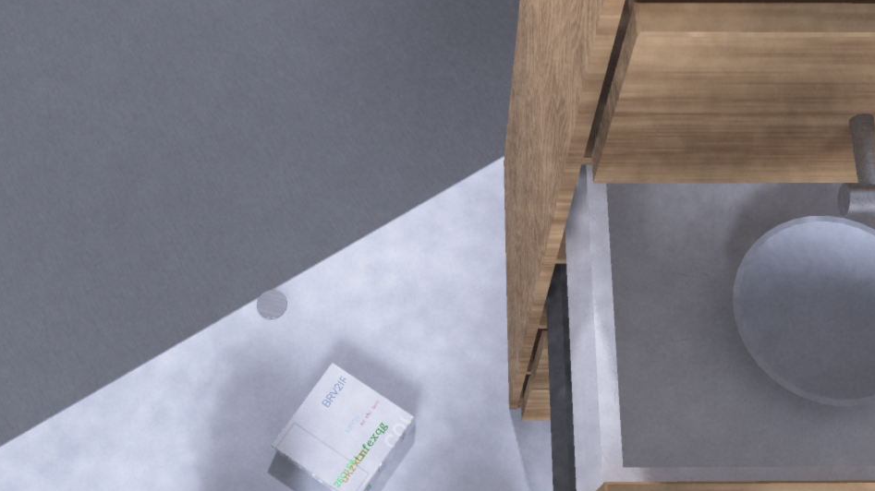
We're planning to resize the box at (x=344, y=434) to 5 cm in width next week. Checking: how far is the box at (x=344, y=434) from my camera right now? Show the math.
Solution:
Real size ≈ 8.3 cm
Opposite edges: (301, 404), (387, 463)
Apparent size = √((387 − 301)² + (463 − 404)²) = 104 px
Focal length ≈ 990 px
Depth = focal length × real size ÷ apparent size = 990 × 8.3 ÷ 104 = 79.0 cm
